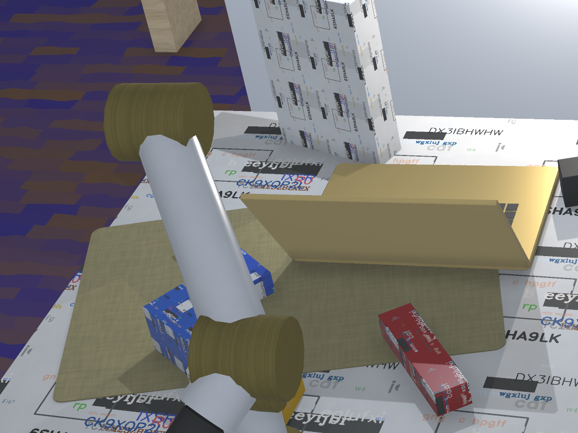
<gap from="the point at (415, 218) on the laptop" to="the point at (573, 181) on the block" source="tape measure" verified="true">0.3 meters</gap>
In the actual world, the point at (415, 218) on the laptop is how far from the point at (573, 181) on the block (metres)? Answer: 0.3 m
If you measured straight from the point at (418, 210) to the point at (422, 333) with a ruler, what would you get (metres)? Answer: 0.16 m
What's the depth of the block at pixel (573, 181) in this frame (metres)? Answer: 2.28 m
